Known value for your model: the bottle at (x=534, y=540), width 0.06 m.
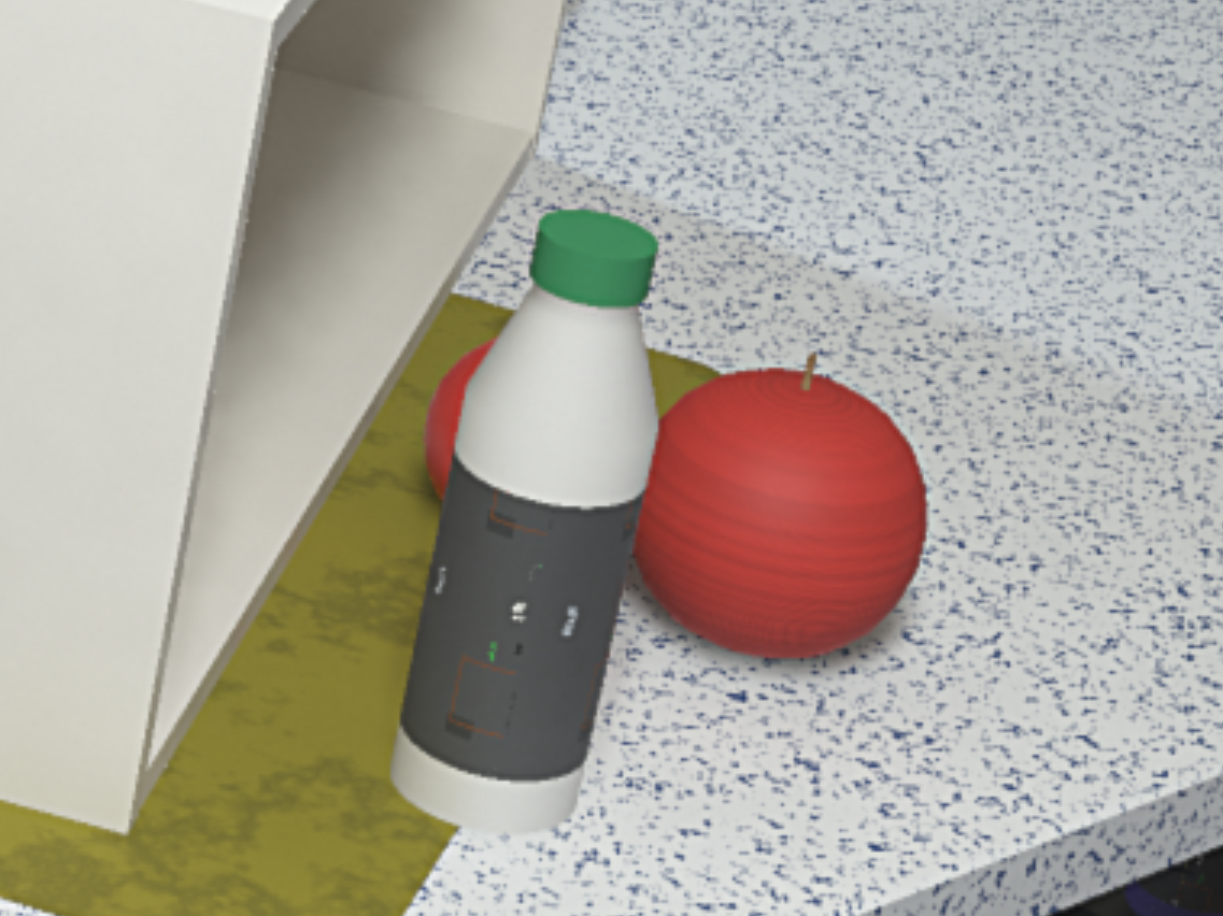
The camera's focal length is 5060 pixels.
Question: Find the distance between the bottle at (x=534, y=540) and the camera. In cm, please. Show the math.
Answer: Physical span ≈ 6.0 cm (your figure)
Opposite edges: (443, 501), (633, 540)
Span in the image = √((633 − 443)² + (540 − 501)²) = 194 px
Depth = focal length × physical span ÷ span in the image = 5060 × 6.0 ÷ 194 = 156.5 cm
